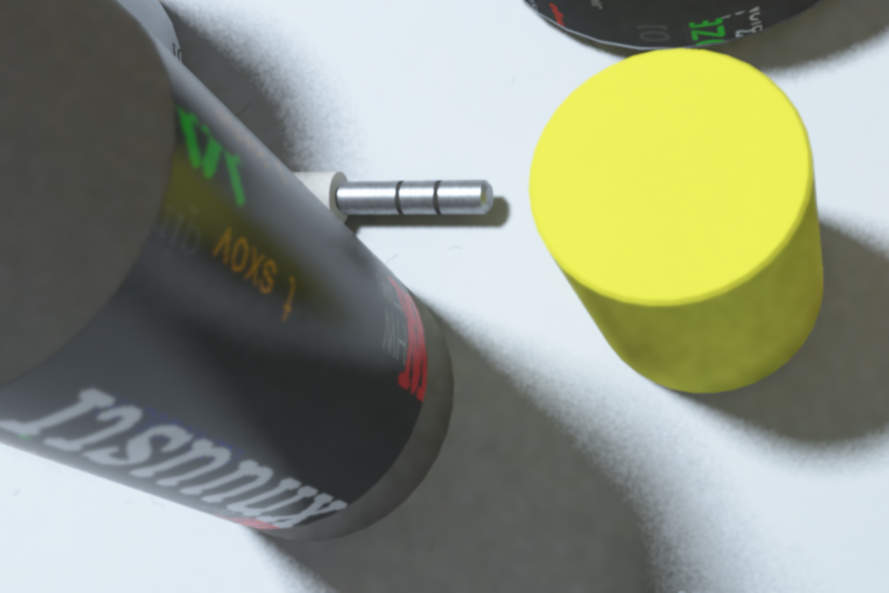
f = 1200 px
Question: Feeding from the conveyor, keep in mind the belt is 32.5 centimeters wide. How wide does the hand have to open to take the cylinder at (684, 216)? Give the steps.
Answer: Depth: about 16.3 cm
Edges: (539, 234), (817, 210)
Size in the image = sqrt((817 - 539)^2 + (234 - 210)^2) = 279 px
Real size = depth * size in the image / focal length = 16.3 * 279 / 1200 = 3.8 cm
